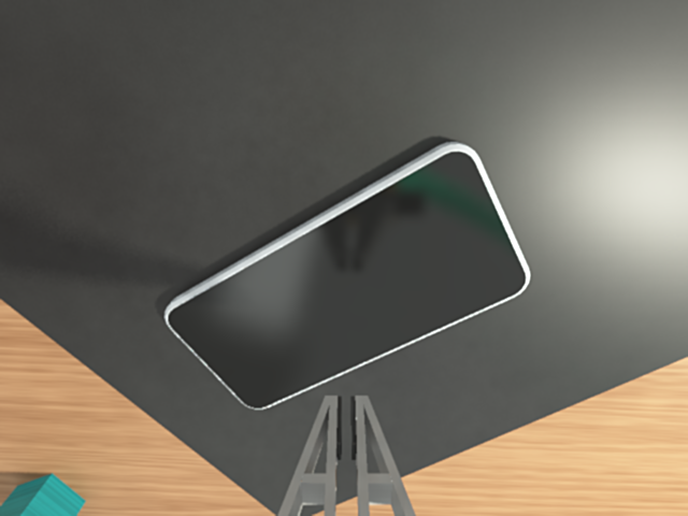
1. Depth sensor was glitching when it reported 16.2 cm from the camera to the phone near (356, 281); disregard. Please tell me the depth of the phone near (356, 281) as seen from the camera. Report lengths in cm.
In camera coordinates, the phone near (356, 281) has a depth of 15.5 cm.
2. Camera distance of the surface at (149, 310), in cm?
Relative to the camera, the surface at (149, 310) sits at a depth of 17.4 cm.
